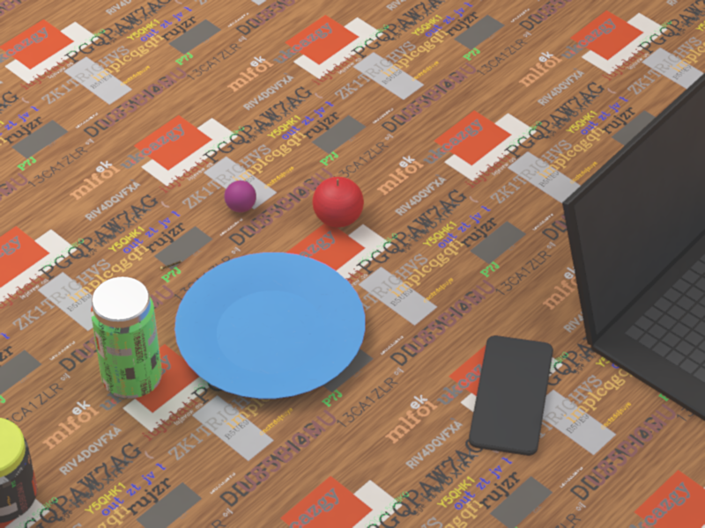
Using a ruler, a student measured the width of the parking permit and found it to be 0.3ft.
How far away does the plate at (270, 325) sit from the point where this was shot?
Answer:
The plate at (270, 325) sits about 7.5ft away.
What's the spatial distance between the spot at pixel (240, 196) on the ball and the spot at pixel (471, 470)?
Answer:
It's about 1.5ft.
